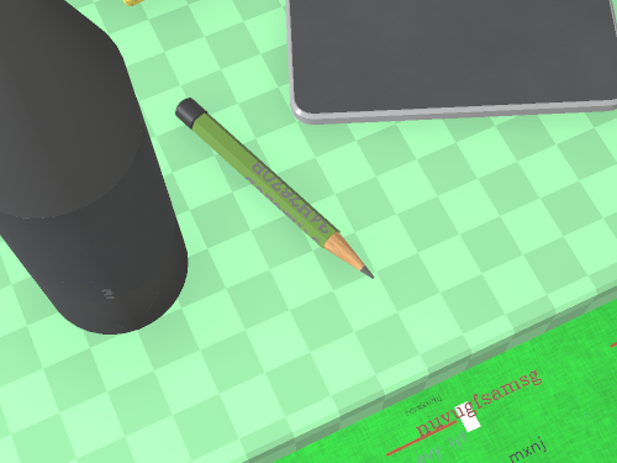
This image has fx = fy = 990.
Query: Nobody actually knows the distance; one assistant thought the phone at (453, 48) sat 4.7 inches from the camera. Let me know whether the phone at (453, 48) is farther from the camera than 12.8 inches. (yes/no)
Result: yes
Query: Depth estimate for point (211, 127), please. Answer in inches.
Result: 17
